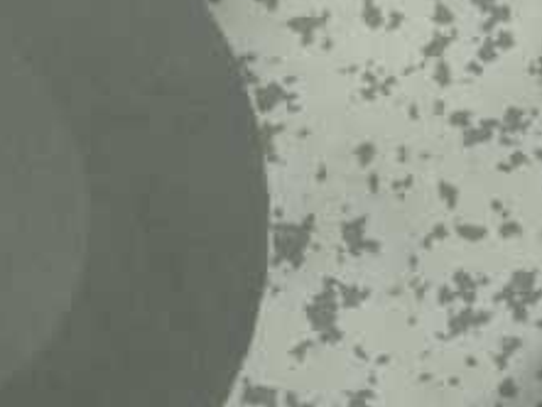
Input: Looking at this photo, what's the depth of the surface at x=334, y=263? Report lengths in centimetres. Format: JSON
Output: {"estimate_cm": 24.1}
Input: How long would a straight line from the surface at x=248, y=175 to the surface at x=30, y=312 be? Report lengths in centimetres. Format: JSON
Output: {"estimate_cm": 7.9}
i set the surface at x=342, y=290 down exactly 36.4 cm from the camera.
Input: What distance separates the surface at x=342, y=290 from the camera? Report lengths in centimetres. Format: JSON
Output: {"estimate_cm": 36.4}
